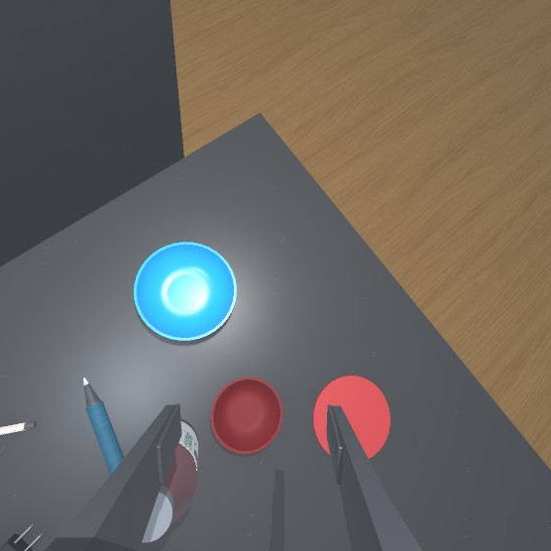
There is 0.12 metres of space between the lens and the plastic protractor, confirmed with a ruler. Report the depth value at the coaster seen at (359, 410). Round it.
~0.44 metres
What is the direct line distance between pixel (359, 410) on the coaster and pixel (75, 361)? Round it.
~0.34 metres
